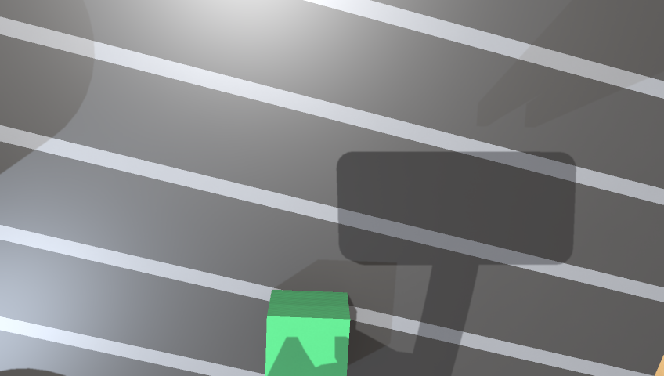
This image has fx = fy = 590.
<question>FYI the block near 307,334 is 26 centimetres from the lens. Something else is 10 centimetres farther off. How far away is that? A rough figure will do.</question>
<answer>36 centimetres</answer>
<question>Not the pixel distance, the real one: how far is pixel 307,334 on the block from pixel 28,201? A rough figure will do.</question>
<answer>approx. 14 centimetres</answer>
